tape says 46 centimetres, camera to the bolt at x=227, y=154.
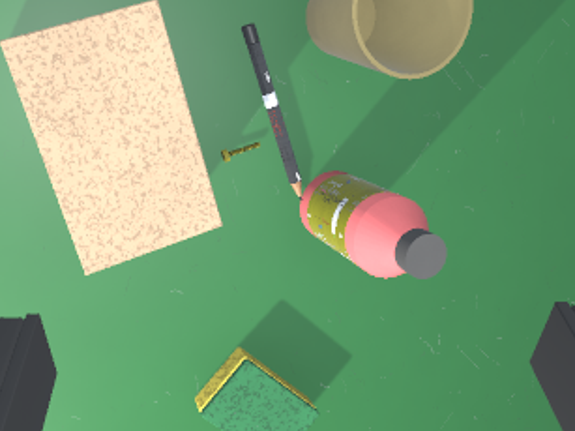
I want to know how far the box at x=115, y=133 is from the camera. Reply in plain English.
The camera is separated from the box at x=115, y=133 by 35.5 centimetres.

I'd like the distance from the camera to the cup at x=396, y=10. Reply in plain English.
Measured from the camera, the cup at x=396, y=10 is 46 centimetres away.

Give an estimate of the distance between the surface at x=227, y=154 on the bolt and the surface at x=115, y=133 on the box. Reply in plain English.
From the surface at x=227, y=154 on the bolt to the surface at x=115, y=133 on the box it is 11.9 centimetres.

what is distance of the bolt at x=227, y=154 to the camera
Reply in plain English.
The depth of the bolt at x=227, y=154 is 46 centimetres.

